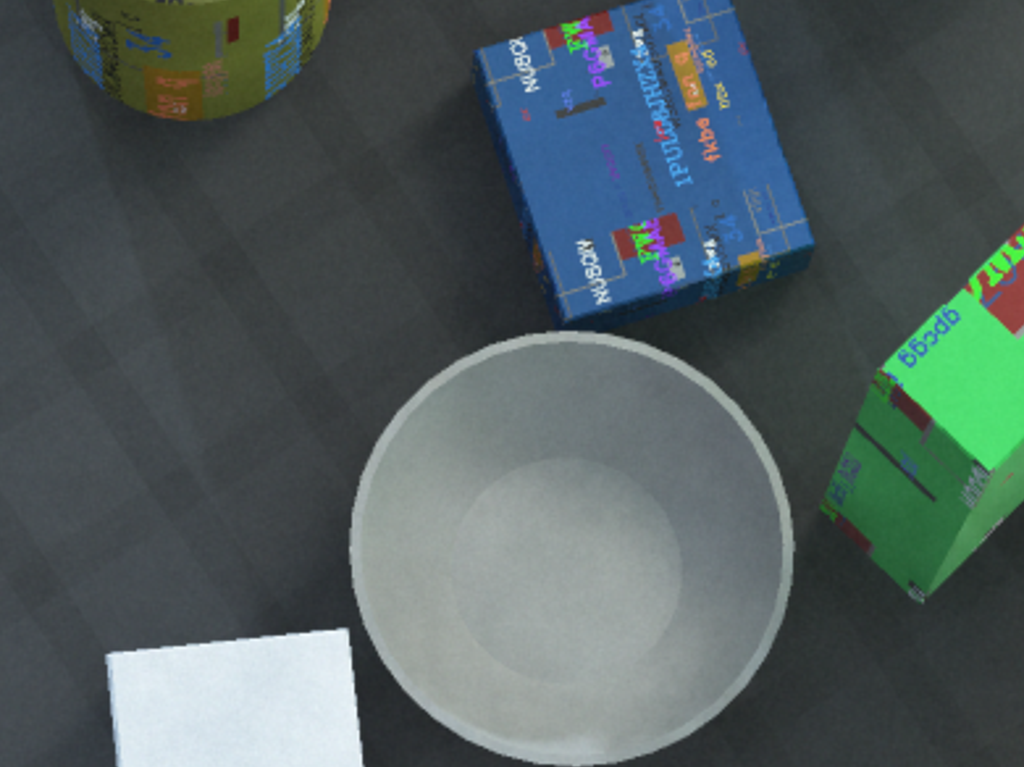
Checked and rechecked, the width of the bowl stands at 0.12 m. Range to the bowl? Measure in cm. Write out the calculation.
Real size ≈ 12.0 cm (given)
Edge pixels: (417, 394), (725, 702)
Apparent size = √((725 − 417)² + (702 − 394)²) = 436 px
Focal length ≈ 6010 px
Distance from the camera = focal length × real size / apparent size = 6010 × 12.0 / 436 = 165.4 cm
